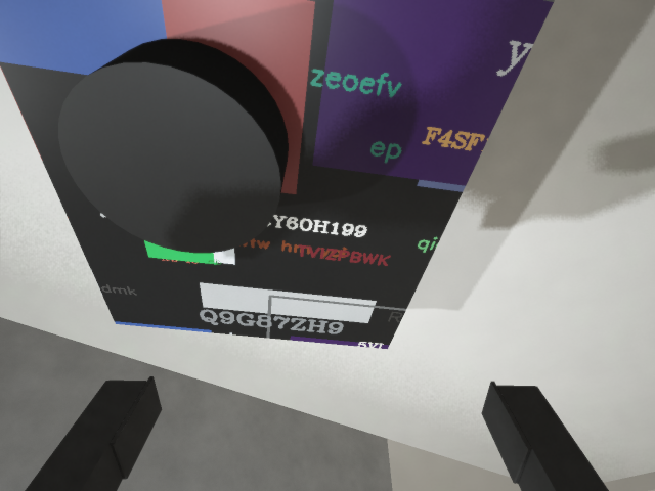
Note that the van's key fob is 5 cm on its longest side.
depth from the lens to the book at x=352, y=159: 11.2 cm
